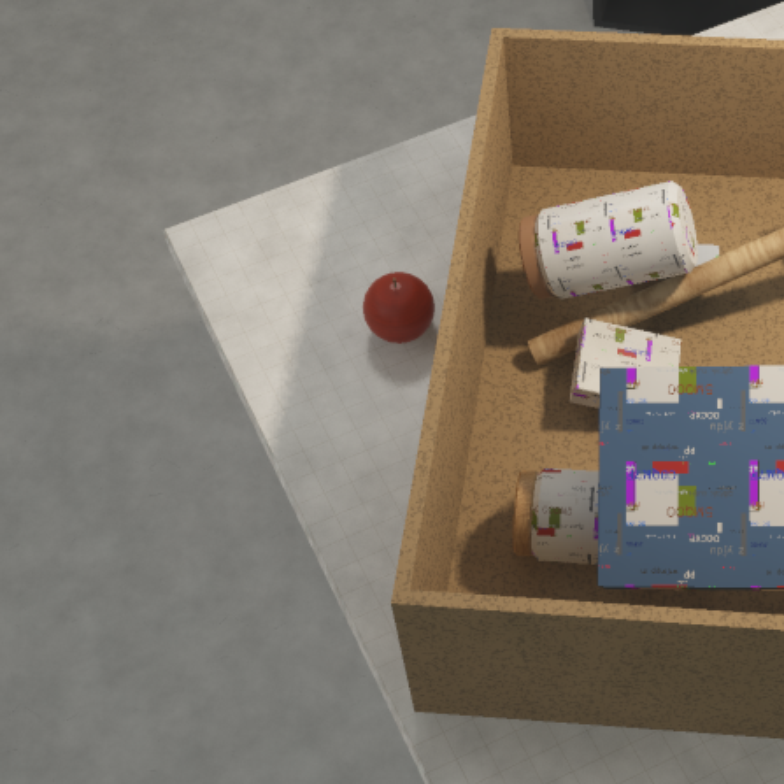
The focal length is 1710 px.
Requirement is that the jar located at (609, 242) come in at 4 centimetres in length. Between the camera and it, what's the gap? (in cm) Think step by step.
Physical size ~ 14.9 cm
Opposite edges: (523, 261), (693, 224)
Size in pixels = sqrt((693 - 523)**2 + (261 - 224)**2) = 174 px
Depth = focal length * physical size / size in pixels = 1710 * 14.9 / 174 = 146.4 cm
